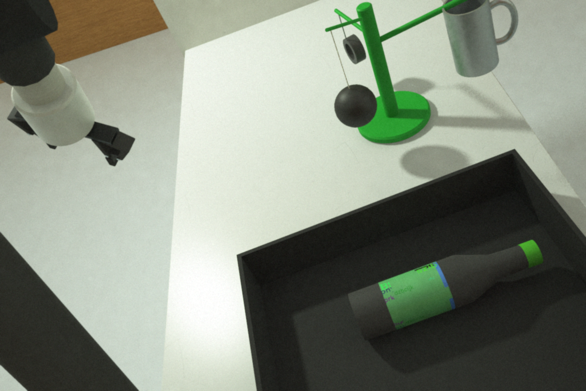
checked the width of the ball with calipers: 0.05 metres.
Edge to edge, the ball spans 0.05 metres.
